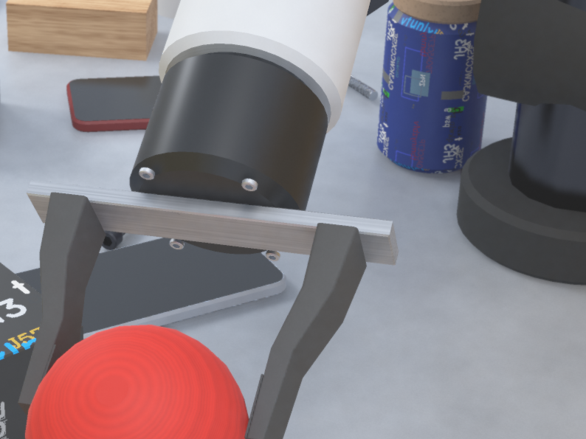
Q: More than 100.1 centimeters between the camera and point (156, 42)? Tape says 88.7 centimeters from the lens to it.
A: no
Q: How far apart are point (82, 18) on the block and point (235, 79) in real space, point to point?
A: approx. 50.1 centimeters
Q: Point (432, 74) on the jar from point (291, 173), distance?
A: approx. 37.1 centimeters
